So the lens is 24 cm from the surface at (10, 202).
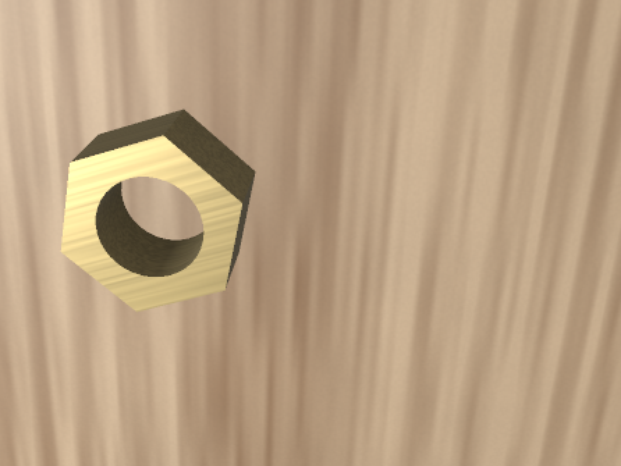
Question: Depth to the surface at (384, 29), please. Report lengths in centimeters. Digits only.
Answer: 21.2

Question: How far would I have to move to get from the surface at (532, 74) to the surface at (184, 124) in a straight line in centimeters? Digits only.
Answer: 8.8

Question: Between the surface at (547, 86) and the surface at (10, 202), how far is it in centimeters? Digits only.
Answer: 14.9

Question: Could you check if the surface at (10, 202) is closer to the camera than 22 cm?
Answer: no

